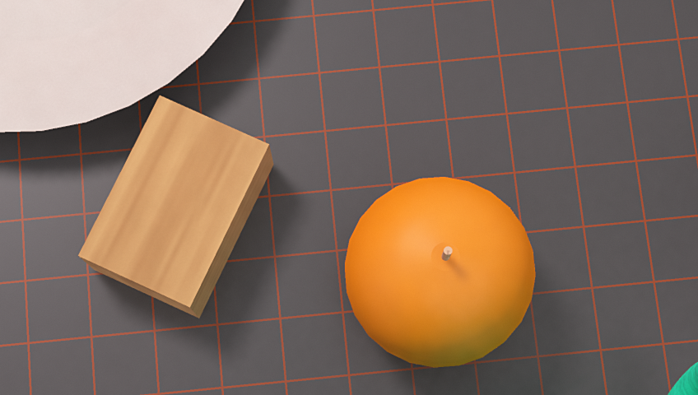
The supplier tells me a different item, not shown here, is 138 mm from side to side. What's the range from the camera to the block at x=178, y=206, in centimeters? Close to 43.2 centimeters.
